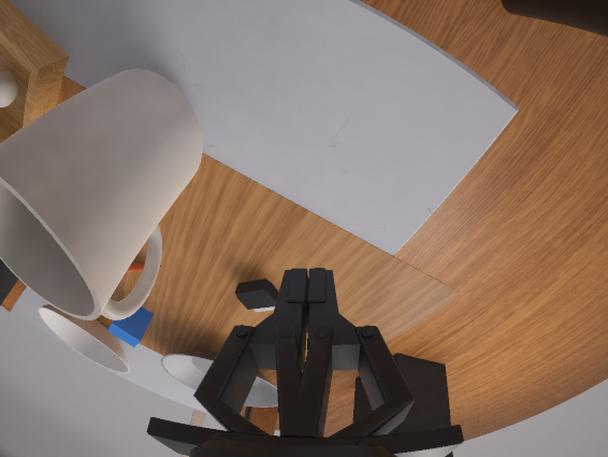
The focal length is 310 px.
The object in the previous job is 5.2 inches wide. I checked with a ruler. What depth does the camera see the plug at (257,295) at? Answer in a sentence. That's 8.8 inches.
